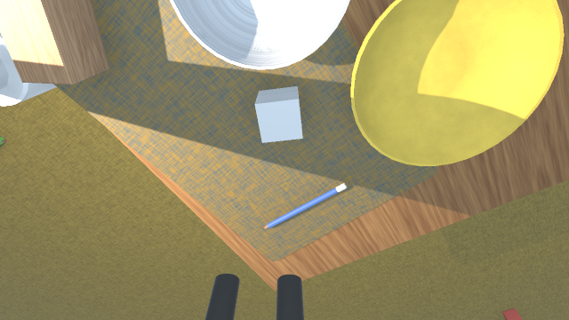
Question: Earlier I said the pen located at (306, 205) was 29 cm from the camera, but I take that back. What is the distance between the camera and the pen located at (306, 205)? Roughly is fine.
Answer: 41 cm

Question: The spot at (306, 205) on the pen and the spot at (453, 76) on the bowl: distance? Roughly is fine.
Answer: 24 cm

